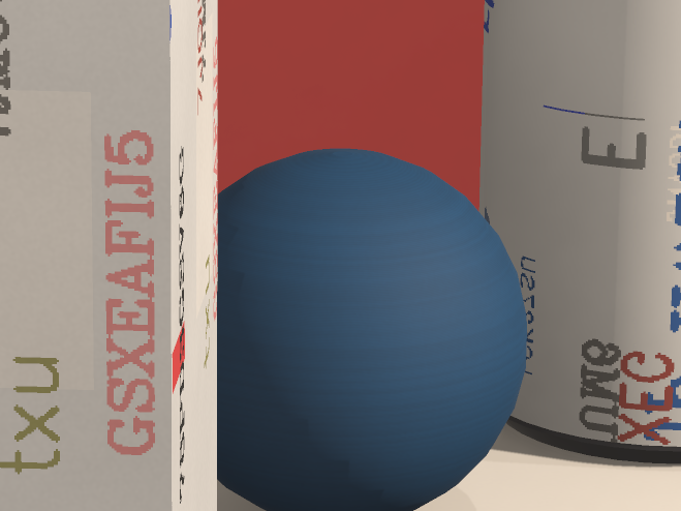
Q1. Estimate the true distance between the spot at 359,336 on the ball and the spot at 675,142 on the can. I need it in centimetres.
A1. About 8.3 cm.

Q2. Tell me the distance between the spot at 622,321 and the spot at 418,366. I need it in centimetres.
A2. About 6.9 cm.

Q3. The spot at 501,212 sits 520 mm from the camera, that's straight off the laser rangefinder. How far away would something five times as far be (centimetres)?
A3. 260 cm.

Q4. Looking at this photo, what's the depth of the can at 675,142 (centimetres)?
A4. About 49.4 cm.

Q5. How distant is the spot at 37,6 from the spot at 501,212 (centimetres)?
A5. About 18.4 cm.

